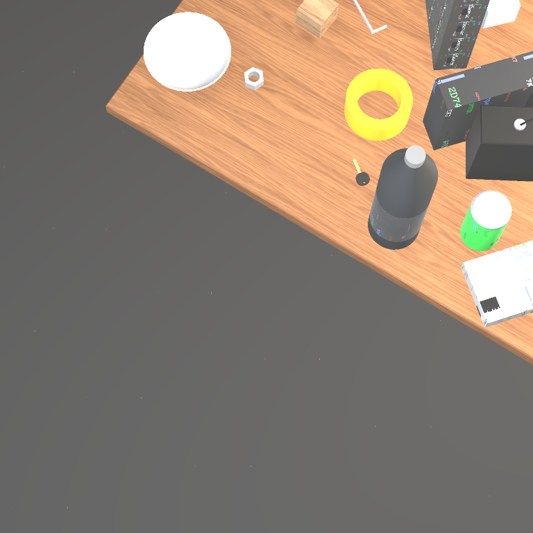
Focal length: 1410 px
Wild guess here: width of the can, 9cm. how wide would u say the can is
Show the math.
Distance: about 226.6 cm
Edge pixels: (467, 211), (503, 229)
Apparent span = sqrt((503 - 467)^2 + (229 - 211)^2) = 40 px
True span = distance * apparent span / focal length = 226.6 * 40 / 1410 = 6.4 cm
